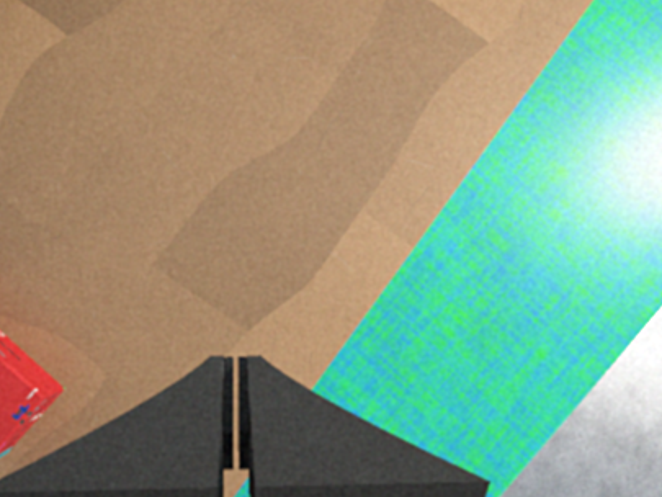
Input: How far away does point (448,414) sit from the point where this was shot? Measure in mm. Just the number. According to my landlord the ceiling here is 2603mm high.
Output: 201
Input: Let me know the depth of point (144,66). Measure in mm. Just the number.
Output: 196
